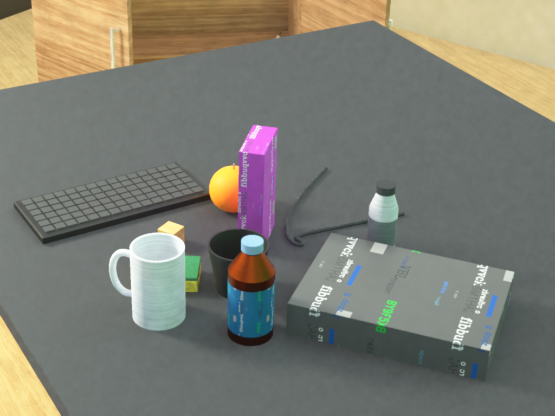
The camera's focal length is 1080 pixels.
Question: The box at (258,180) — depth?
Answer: About 1.63 m.

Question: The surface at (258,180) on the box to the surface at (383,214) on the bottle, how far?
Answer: About 0.2 m.

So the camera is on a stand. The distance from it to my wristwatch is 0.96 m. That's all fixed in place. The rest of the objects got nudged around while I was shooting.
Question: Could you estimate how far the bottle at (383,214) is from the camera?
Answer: About 1.64 m.

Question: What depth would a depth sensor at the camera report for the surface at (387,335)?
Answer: About 1.47 m.

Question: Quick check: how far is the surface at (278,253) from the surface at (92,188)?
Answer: About 0.35 m.

